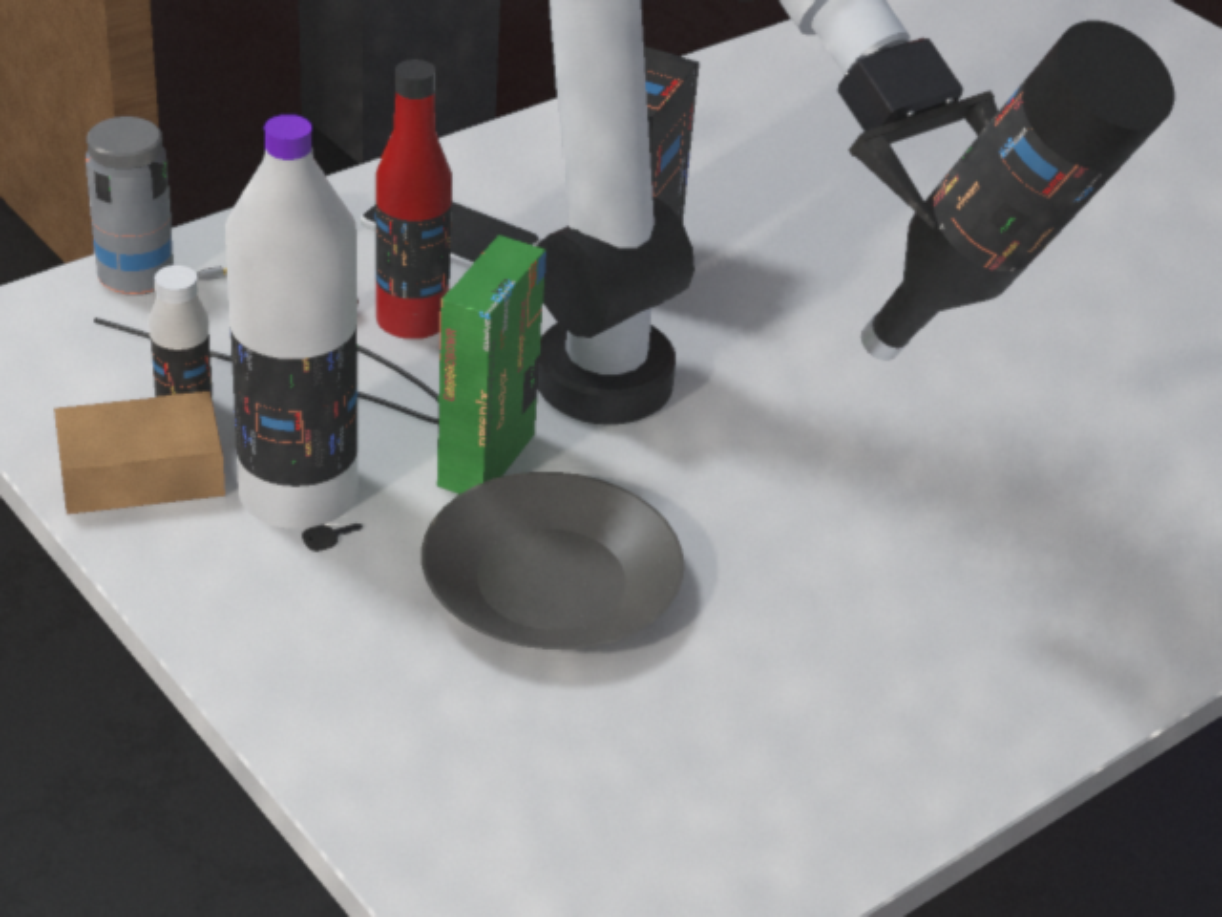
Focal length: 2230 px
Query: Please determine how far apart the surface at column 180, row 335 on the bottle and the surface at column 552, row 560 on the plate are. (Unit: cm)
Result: 32 centimeters
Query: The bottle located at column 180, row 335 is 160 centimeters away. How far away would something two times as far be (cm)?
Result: 320 centimeters
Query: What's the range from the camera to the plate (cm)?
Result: 156 centimeters
